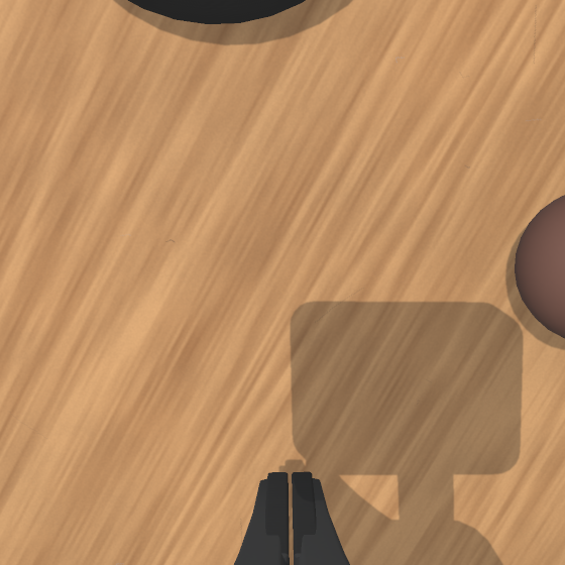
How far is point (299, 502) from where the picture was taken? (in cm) 13.3 centimetres or so.
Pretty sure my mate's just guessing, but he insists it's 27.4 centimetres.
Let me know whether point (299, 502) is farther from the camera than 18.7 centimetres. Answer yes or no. no
